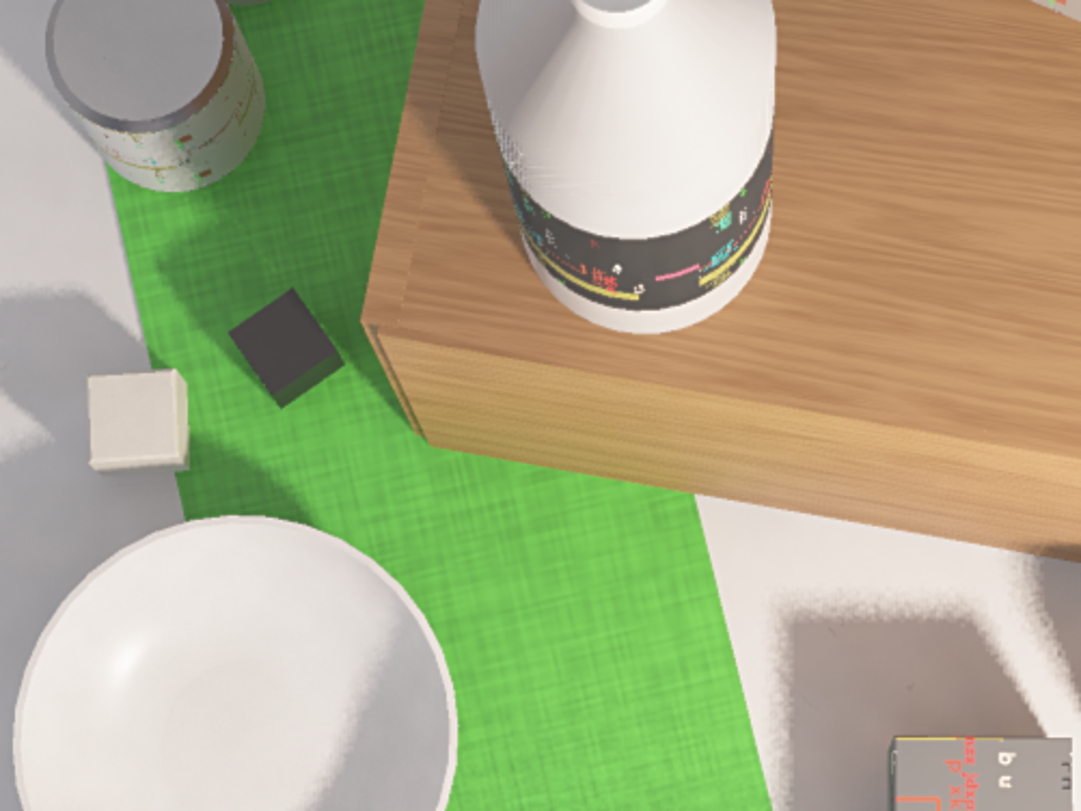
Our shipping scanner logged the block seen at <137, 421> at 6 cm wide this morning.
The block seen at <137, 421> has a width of 6 cm.
